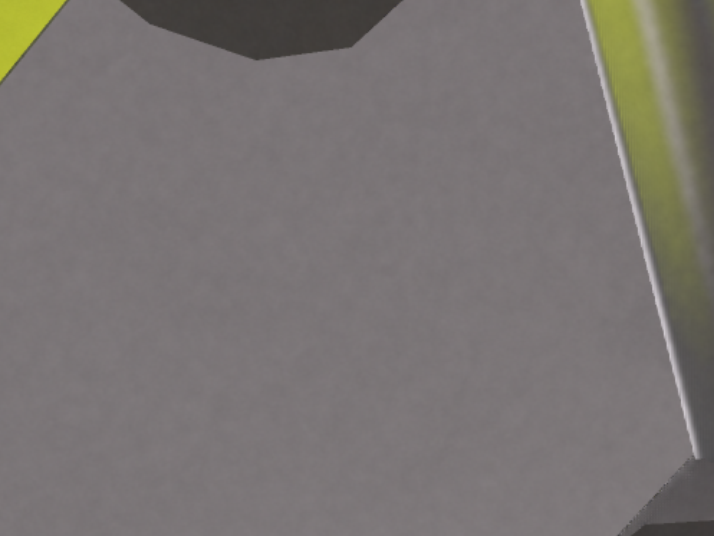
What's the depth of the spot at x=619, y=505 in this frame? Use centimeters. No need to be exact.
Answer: about 90cm
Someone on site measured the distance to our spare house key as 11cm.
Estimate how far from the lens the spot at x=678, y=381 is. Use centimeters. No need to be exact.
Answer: about 69cm
